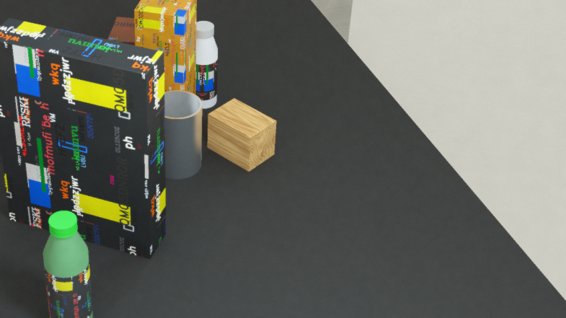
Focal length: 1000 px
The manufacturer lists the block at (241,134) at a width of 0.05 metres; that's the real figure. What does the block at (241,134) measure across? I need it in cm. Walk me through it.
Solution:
Physical size = 5.0 cm, as given
There's nothing to calculate: the width is 5.0 cm.
